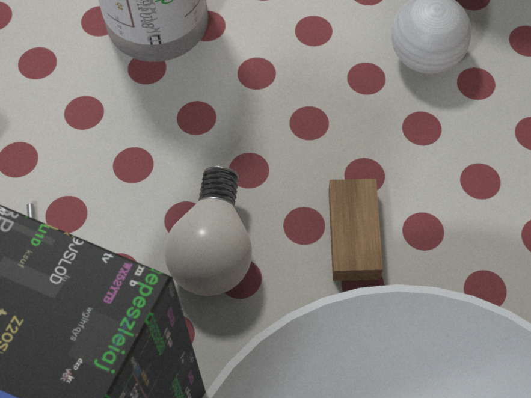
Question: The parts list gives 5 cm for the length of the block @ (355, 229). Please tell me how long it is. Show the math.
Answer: True size ≈ 5.0 cm (your figure)
There's nothing to calculate: the length is 5.0 cm.
